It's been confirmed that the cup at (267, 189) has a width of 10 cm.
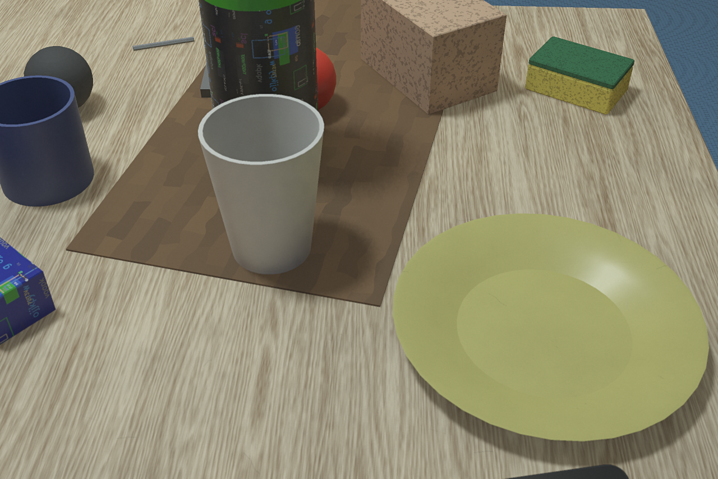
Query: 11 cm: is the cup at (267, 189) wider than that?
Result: No.
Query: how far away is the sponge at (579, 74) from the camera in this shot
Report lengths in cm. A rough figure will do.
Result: Approx. 106 cm.
